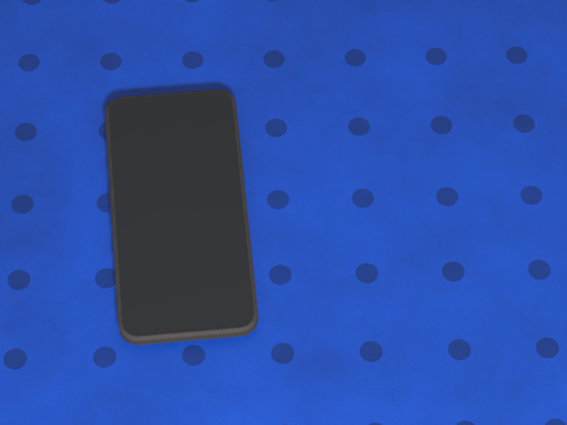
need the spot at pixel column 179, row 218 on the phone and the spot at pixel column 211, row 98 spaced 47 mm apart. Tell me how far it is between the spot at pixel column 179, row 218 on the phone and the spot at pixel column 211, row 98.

The 3D distance between the spot at pixel column 179, row 218 on the phone and the spot at pixel column 211, row 98 comes to 75 mm.

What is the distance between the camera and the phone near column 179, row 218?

Along the camera's viewing axis, the phone near column 179, row 218 is 990 mm out.

